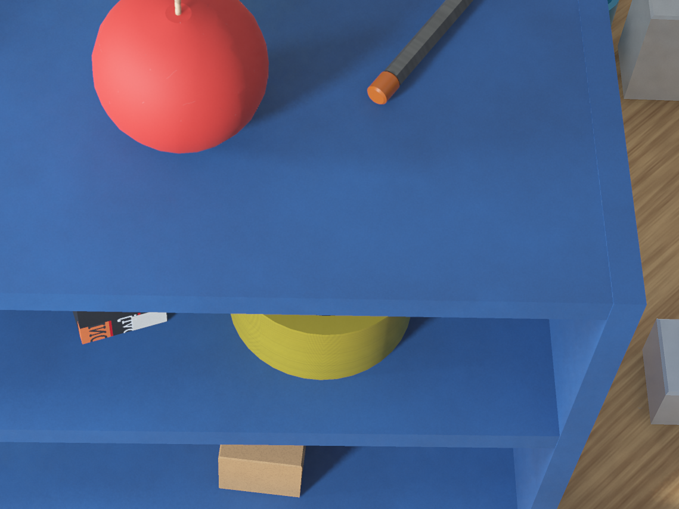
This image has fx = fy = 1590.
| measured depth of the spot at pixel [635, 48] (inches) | 49.2 |
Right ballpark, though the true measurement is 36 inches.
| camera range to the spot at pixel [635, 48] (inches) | 36 |
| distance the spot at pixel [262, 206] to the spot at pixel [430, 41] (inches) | 3.4 |
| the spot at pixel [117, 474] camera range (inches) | 26.8 |
